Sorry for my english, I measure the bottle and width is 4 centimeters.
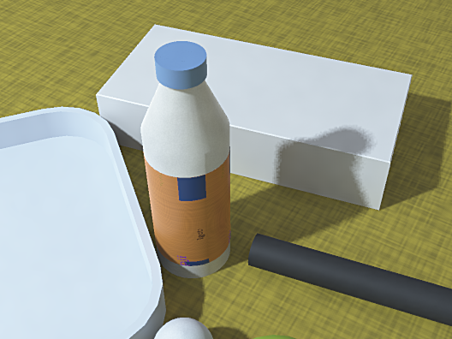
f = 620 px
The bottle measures 4 centimeters across.
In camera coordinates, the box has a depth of 38 centimeters.
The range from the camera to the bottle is 28 centimeters.
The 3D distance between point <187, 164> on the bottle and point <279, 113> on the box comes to 11 centimeters.
